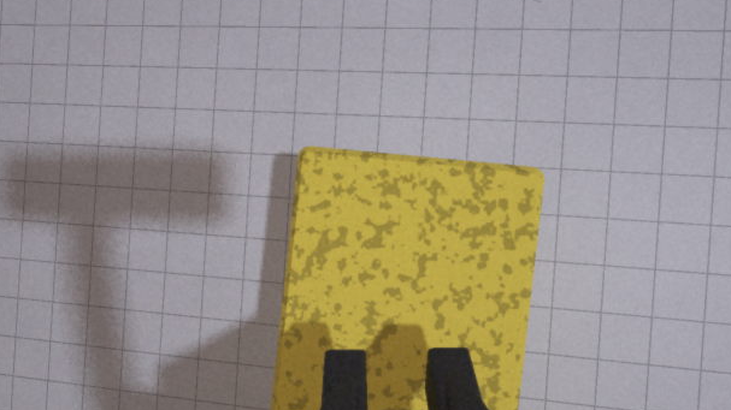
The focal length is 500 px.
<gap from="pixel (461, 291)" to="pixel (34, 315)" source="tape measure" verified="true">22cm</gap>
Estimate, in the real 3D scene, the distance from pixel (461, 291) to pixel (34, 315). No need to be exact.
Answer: 22cm
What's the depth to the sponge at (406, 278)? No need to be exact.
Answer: around 19cm
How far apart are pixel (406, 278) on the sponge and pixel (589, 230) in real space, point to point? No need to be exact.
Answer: around 9cm
